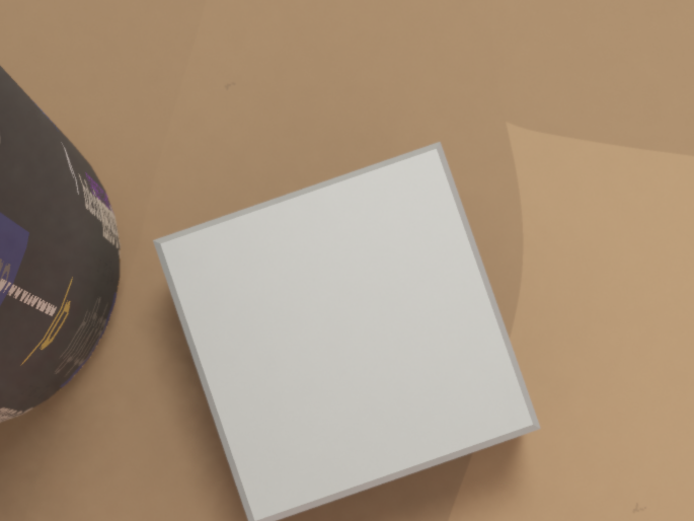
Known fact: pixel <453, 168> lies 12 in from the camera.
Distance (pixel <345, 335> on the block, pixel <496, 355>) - 0.7 in.
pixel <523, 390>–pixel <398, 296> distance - 0.7 in.
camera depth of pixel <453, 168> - 12 in.
